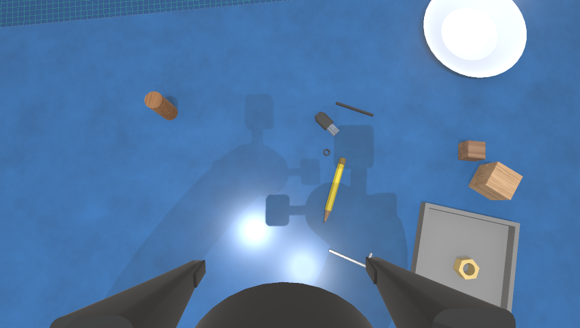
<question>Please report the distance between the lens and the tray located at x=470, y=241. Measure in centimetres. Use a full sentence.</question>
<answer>The tray located at x=470, y=241 has a depth from the camera of 40.4 cm.</answer>
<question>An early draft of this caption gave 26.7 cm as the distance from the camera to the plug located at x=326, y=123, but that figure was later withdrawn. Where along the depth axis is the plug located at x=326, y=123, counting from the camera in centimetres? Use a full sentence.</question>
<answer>In camera coordinates, the plug located at x=326, y=123 has a depth of 41.7 cm.</answer>
